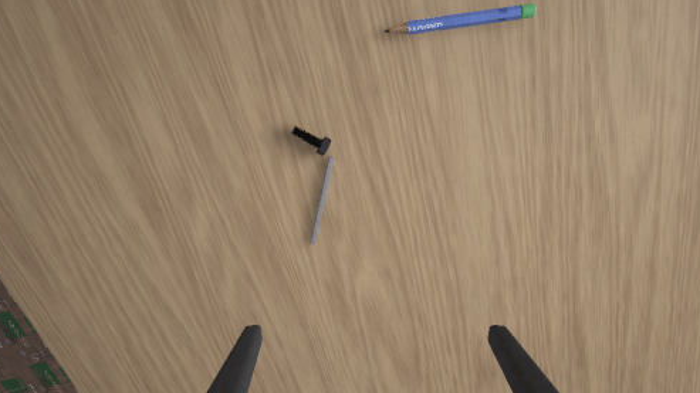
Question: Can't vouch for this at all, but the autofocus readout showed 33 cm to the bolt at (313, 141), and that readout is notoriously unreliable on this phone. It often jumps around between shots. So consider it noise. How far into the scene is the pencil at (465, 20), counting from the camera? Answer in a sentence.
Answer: The pencil at (465, 20) has a depth from the camera of 28.2 cm.

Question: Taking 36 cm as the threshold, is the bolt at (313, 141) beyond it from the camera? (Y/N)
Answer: N.

